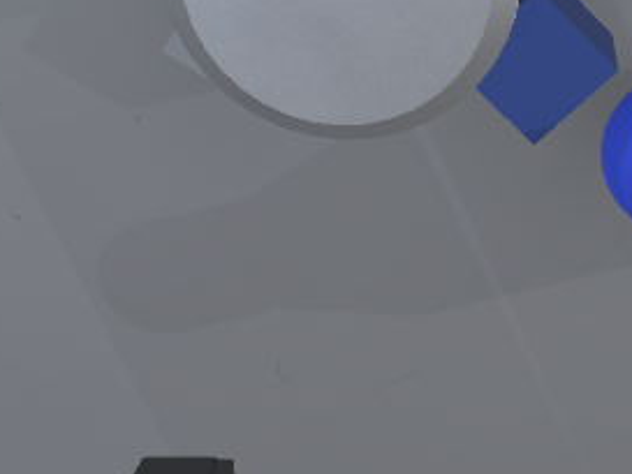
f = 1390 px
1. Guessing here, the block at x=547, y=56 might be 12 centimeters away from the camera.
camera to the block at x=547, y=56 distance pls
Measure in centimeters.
31.3
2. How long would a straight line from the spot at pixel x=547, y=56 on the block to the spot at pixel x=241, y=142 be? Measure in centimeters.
8.8
